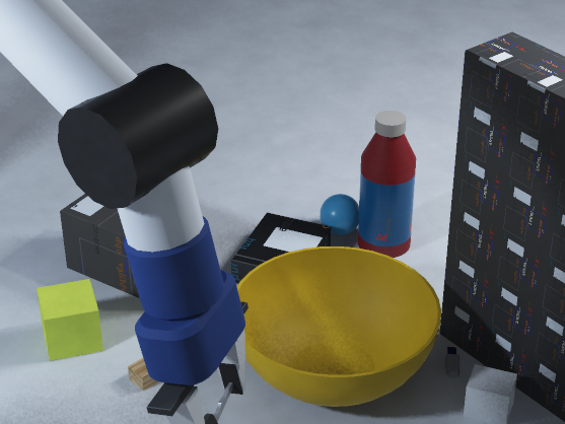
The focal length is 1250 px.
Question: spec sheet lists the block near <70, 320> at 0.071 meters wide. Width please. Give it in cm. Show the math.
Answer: Physical size ~ 7.1 cm (as stated)
No estimate is needed, so the answer is 7.1 cm.
